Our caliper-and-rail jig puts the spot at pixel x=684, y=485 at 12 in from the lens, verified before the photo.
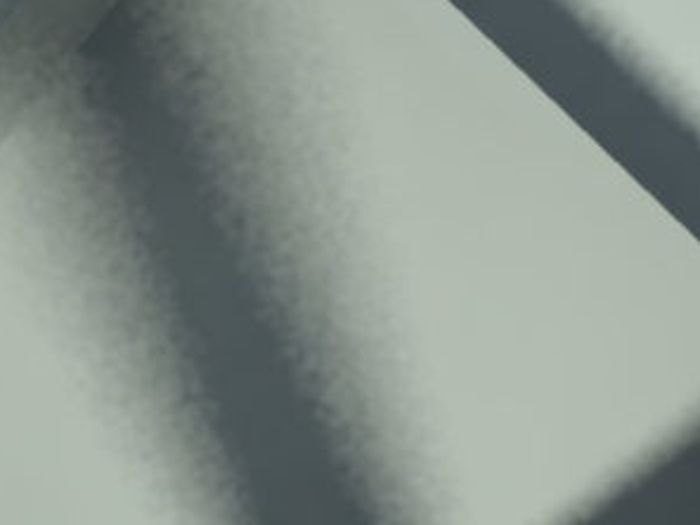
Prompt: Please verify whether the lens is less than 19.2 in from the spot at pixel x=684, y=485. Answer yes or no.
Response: yes

